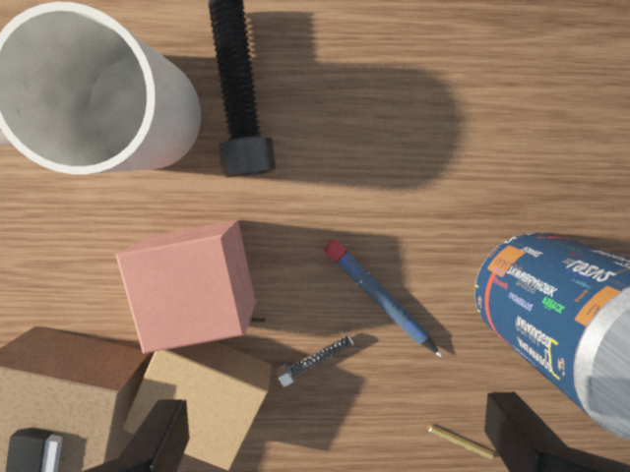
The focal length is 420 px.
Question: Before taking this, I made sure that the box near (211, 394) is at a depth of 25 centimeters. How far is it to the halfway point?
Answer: Going by the figure you gave, it's 12.5 centimeters.

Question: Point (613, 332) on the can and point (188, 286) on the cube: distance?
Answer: Taking depth into account, point (613, 332) on the can and point (188, 286) on the cube are 19.2 centimeters apart.

